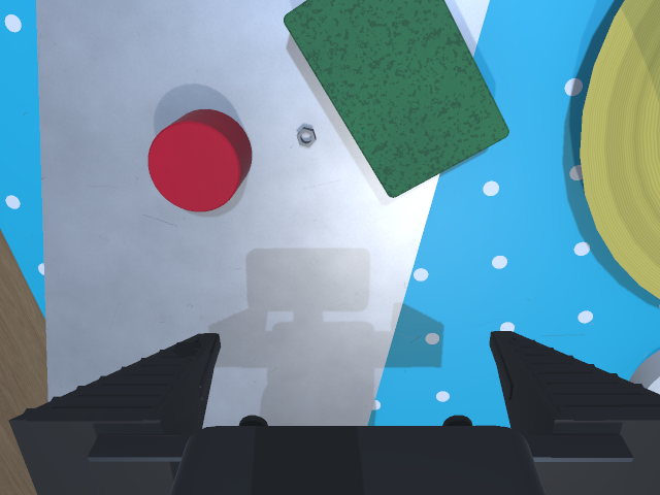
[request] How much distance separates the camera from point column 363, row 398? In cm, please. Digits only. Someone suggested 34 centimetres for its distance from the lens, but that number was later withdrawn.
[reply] 40.4
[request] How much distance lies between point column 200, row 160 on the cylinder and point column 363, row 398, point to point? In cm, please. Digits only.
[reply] 20.5
